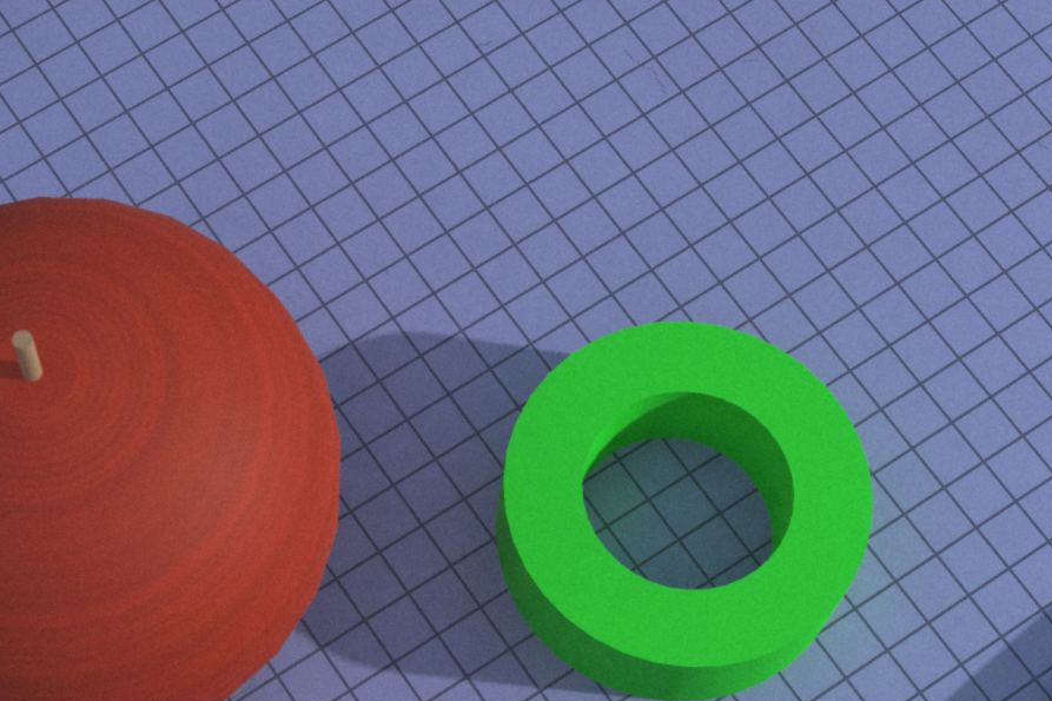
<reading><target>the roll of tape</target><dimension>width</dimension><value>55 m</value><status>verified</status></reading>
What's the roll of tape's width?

That 55 m doesn't fit this picture. I'd estimate 55 millimeters.

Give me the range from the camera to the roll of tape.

361 millimeters

